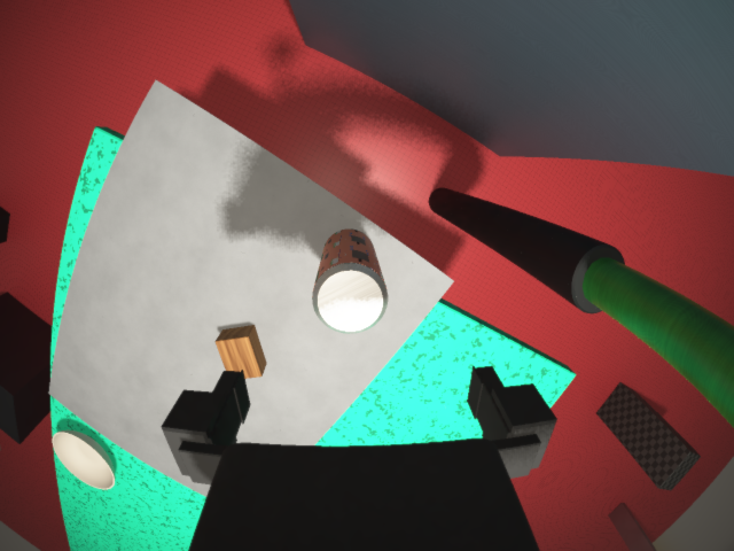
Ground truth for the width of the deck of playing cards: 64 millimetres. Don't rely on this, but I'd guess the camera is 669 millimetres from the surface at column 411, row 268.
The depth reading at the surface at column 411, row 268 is 385 millimetres.
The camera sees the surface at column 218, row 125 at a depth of 327 millimetres.
